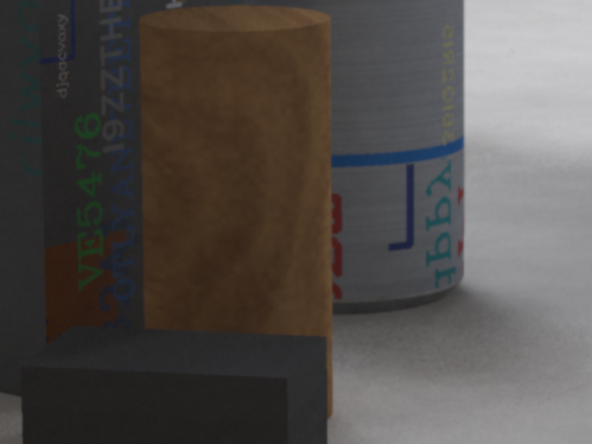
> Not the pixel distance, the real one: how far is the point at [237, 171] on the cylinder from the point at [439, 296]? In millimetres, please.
151
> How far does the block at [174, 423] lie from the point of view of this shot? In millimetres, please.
691
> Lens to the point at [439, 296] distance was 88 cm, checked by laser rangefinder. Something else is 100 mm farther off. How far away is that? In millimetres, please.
980
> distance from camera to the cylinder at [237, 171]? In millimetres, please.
740
